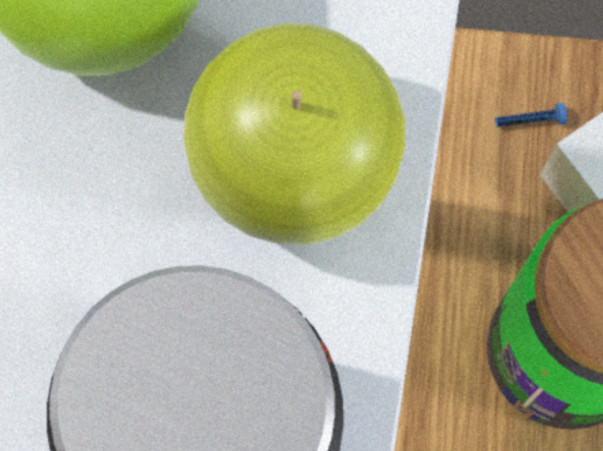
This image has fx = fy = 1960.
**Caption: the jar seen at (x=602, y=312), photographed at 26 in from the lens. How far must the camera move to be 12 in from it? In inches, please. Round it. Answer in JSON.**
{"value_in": 14}

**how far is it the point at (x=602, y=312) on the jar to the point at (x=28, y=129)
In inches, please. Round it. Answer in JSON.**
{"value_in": 8}

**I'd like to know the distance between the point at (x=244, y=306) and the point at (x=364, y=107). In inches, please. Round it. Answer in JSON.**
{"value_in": 4}

